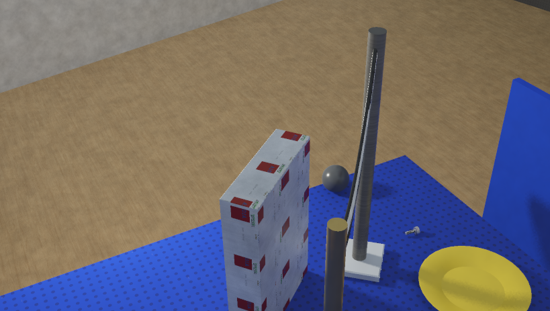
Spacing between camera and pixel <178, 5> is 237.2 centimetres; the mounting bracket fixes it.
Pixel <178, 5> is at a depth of 237.2 centimetres.
